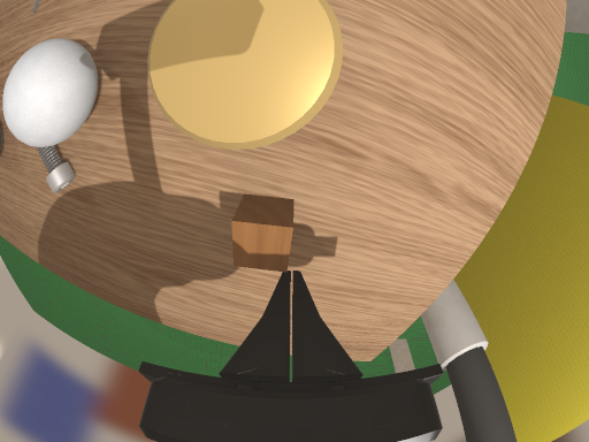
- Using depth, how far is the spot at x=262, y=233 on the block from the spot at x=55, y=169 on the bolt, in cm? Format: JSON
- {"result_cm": 17}
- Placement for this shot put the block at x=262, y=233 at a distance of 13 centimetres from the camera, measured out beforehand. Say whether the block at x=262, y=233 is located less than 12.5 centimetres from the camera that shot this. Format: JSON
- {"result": false}
